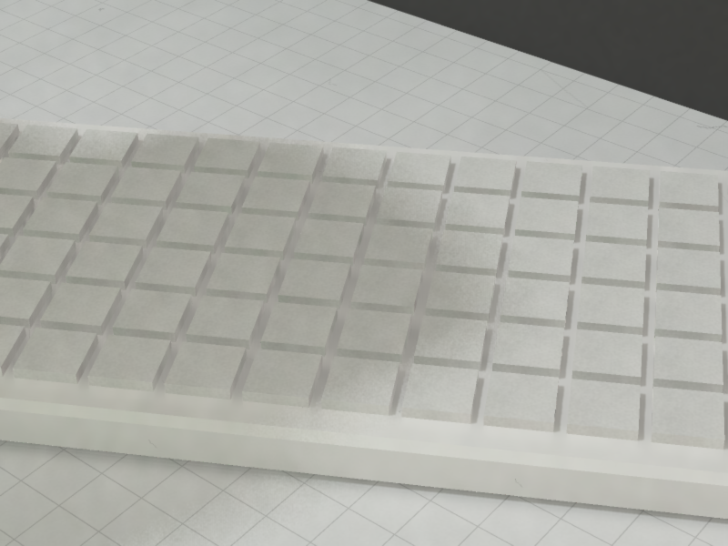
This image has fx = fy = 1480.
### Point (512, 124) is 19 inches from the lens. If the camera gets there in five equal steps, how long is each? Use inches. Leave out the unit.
3.8

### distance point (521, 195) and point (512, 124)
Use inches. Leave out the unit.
2.7

